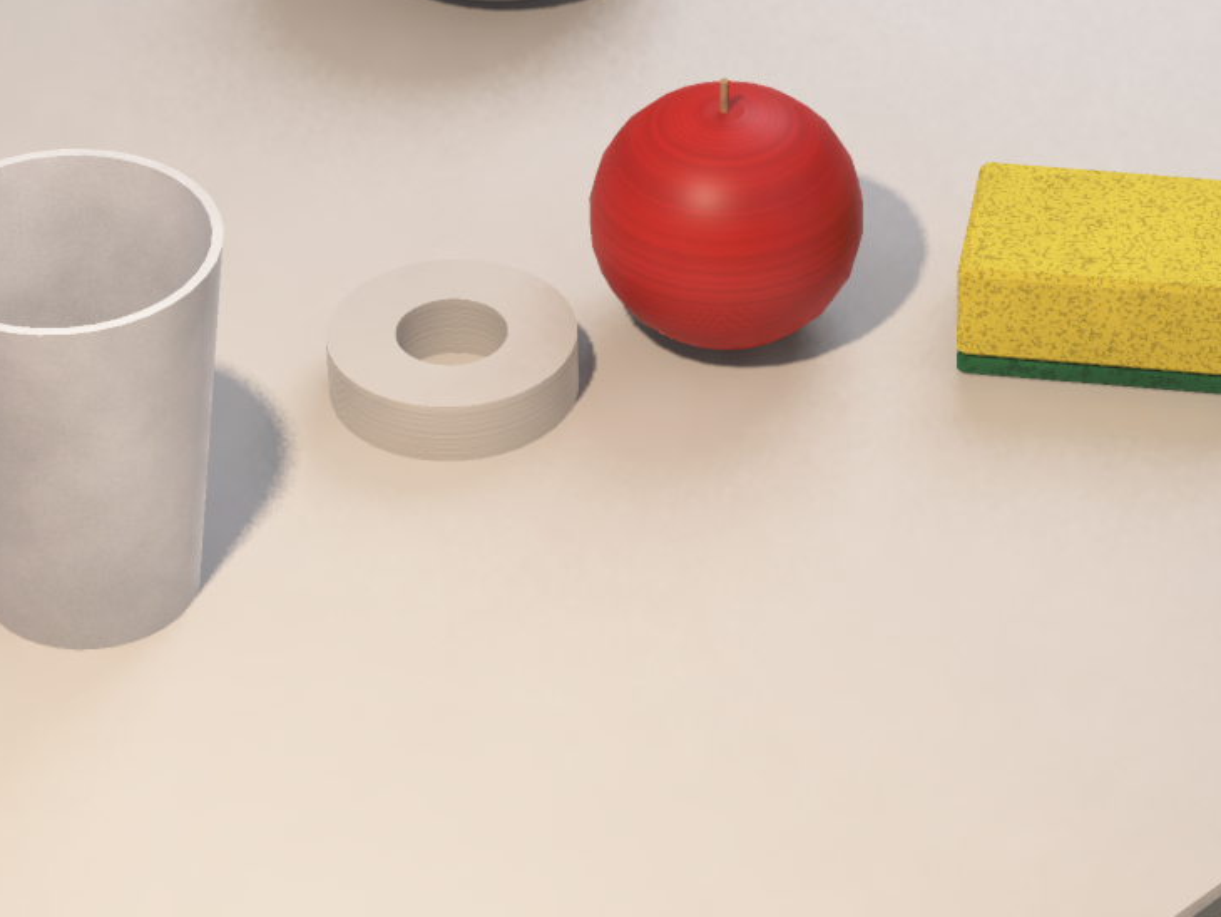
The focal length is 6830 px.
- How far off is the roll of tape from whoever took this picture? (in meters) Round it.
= 1.9
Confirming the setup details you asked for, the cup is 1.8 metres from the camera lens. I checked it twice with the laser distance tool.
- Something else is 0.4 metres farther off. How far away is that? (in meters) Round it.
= 2.2
